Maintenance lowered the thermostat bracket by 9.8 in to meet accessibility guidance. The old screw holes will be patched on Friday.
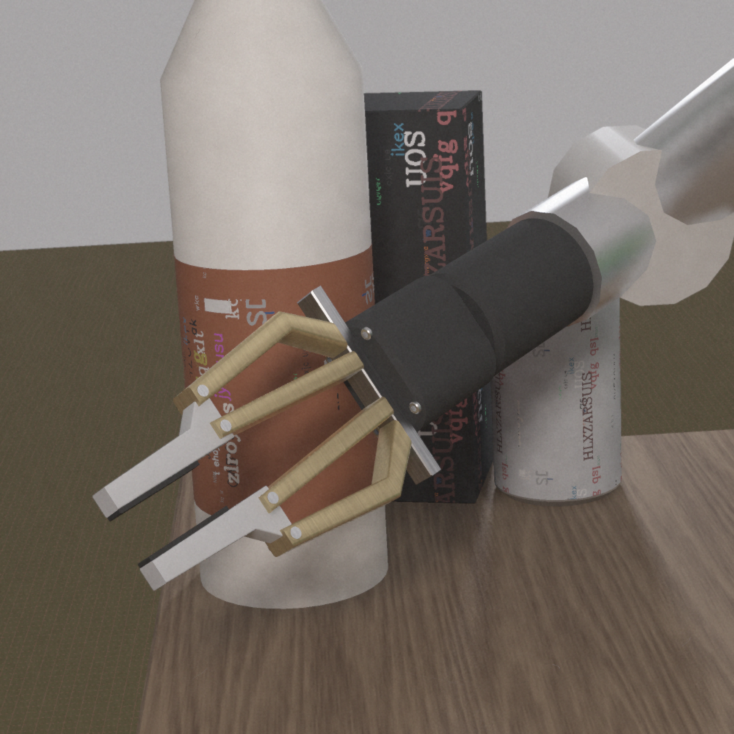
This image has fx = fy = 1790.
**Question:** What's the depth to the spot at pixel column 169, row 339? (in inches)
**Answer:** 165.6 in

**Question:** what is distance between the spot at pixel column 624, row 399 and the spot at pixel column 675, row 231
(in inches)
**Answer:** 110.5 in

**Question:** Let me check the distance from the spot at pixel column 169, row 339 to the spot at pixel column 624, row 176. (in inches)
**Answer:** 136.8 in

